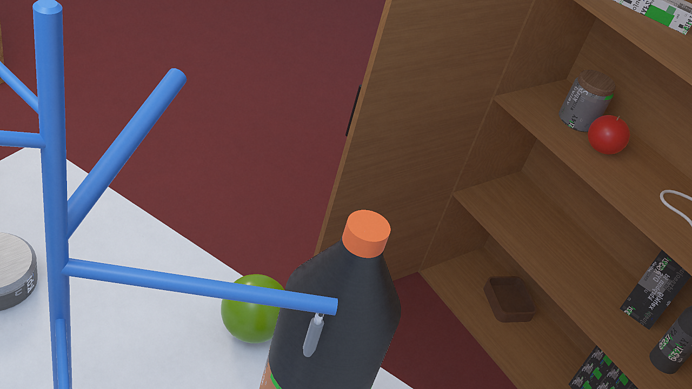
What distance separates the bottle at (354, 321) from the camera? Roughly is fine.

53 centimetres

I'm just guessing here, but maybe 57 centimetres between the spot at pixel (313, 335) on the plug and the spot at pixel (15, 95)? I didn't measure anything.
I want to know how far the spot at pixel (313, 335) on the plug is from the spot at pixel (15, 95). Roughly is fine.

192 centimetres

